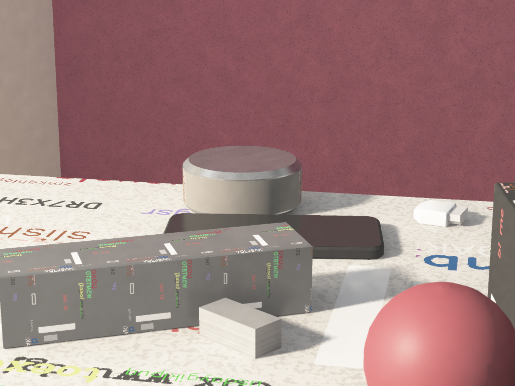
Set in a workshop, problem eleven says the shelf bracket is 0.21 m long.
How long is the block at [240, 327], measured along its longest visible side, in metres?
0.046 m
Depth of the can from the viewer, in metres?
0.76 m
